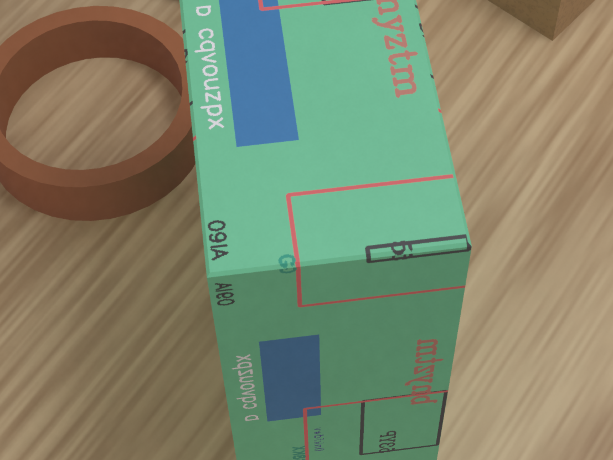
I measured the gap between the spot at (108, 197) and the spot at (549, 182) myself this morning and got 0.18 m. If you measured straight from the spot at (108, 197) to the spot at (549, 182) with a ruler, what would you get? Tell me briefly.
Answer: Measured in 3D, the distance from the spot at (108, 197) to the spot at (549, 182) is 0.18 m.
